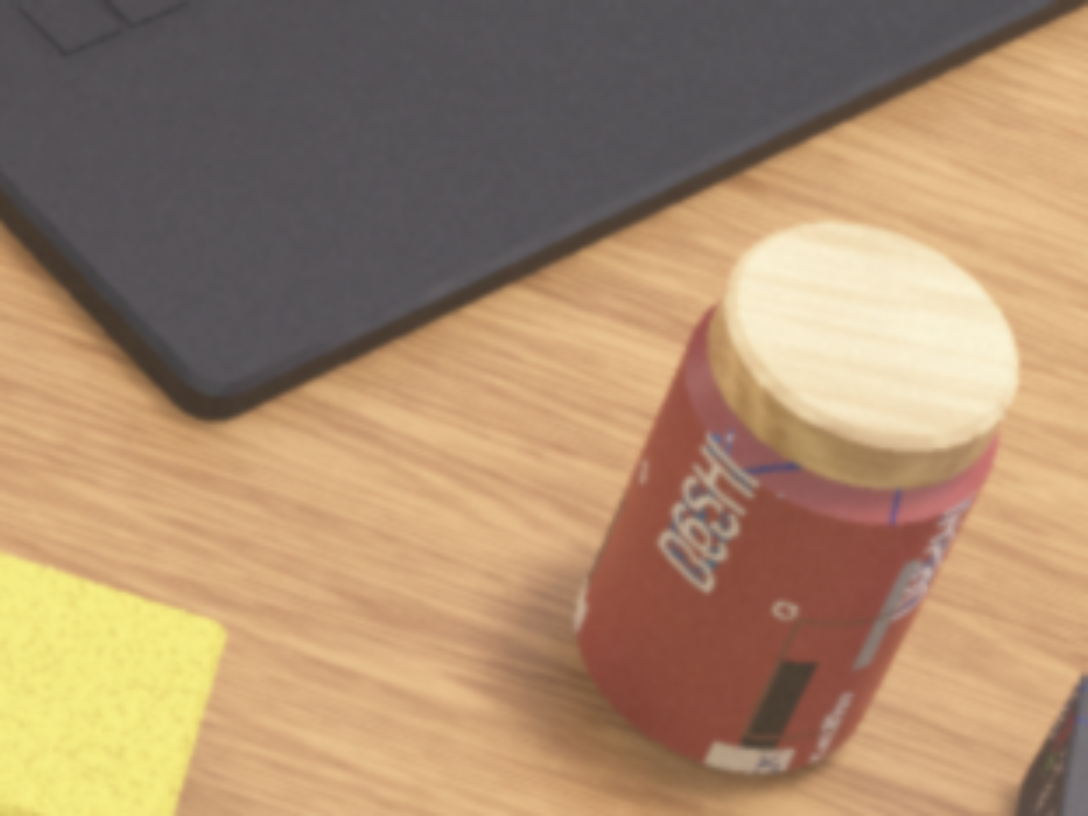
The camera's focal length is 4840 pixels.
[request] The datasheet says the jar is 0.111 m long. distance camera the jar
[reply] 0.906 m
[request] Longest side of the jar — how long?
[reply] 0.111 m
